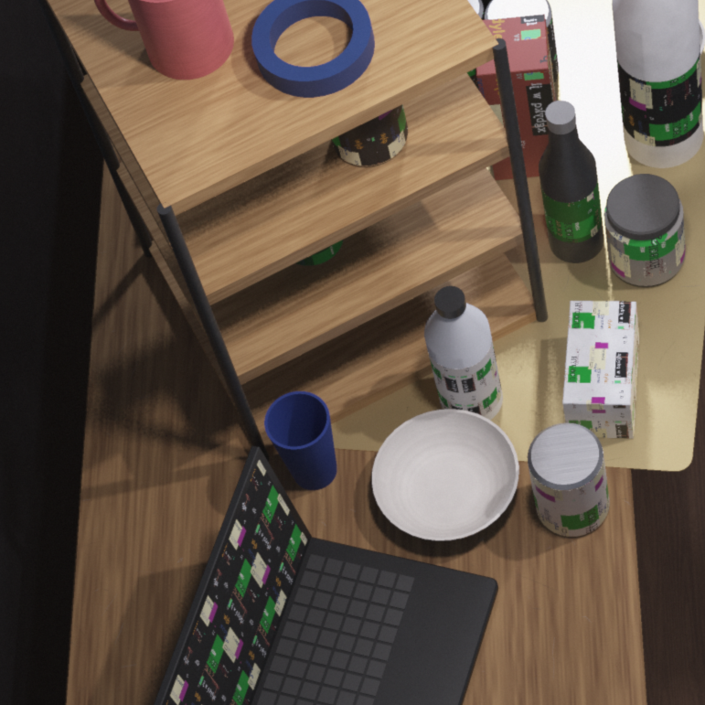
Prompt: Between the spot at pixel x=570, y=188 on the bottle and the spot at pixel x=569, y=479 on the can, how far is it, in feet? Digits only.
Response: 1.1

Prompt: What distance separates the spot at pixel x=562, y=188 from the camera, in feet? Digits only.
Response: 7.8

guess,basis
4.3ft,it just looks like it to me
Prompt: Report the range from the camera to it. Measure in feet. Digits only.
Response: 7.8

